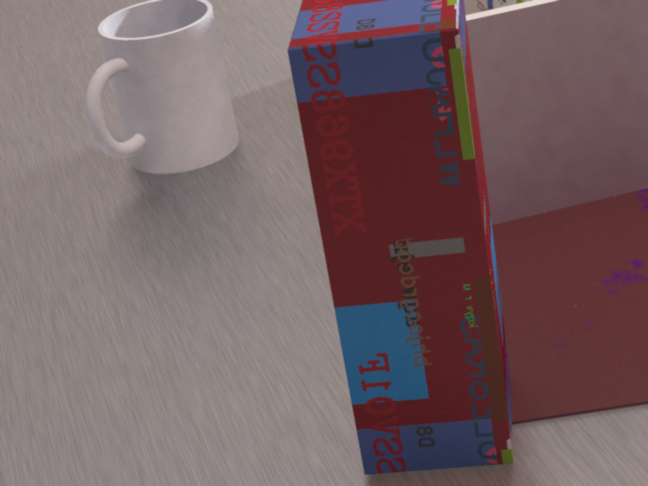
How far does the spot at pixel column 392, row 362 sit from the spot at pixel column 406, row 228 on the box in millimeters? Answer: 63
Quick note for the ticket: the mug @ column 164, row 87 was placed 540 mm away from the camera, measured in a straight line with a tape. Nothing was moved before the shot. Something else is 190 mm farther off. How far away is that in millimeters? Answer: 730
